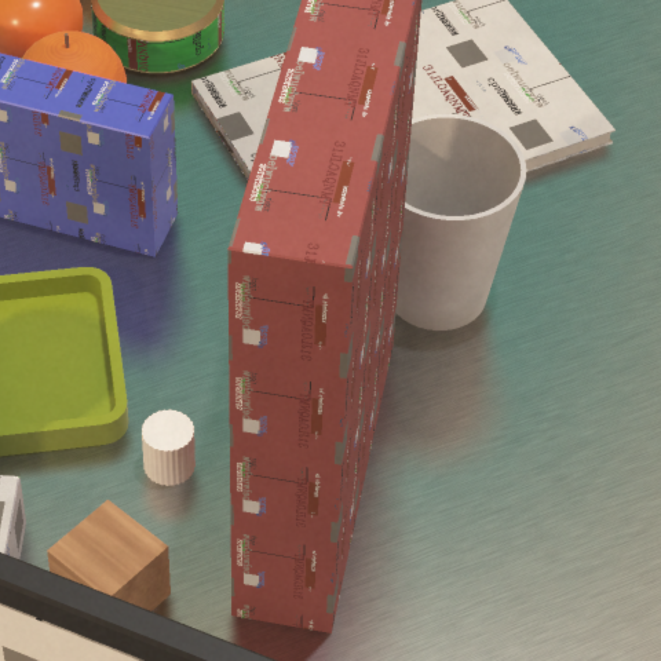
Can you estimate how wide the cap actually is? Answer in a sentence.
The cap has a width of 2.6 centimetres.
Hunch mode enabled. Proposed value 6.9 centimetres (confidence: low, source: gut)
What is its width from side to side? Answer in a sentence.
Edge to edge, the cap spans 2.6 centimetres.
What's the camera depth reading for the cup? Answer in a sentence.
The camera sees the cup at a depth of 108 centimetres.
